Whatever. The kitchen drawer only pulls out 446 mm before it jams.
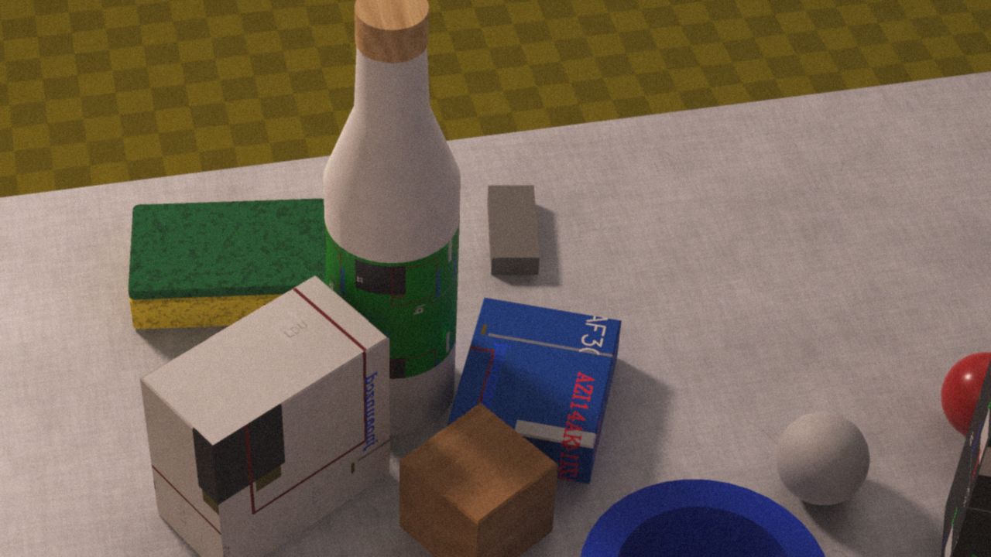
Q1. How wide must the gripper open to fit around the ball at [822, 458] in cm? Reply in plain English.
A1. That'd be about 4.2 centimeters.

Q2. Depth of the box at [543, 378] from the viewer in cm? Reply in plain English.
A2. Around 95 centimeters.

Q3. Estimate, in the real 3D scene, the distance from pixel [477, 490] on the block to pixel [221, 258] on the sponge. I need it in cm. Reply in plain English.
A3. Just about 20.6 centimeters.

